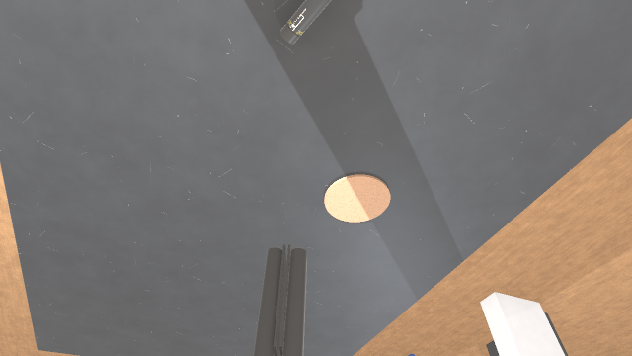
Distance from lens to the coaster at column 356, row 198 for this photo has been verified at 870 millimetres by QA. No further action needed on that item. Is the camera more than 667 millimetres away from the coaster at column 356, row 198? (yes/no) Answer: yes
